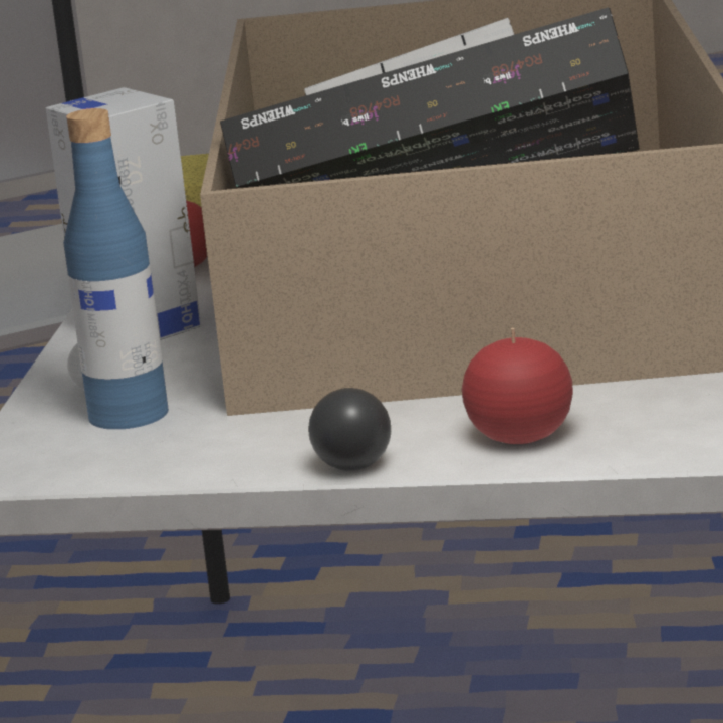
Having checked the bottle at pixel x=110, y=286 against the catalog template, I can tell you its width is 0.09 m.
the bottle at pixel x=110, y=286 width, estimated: 0.09 m.
